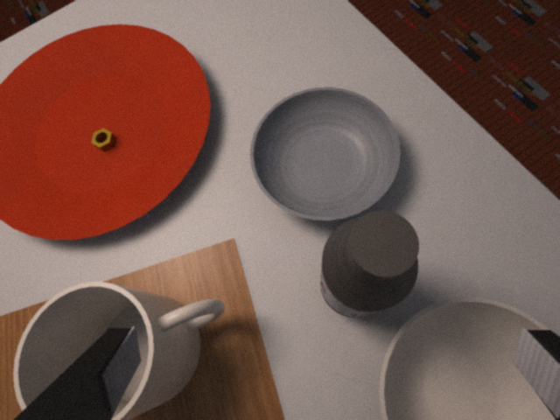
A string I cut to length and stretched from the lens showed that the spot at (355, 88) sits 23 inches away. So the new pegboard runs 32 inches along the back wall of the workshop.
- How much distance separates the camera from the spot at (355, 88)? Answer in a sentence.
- The spot at (355, 88) sits 23 inches from the camera.
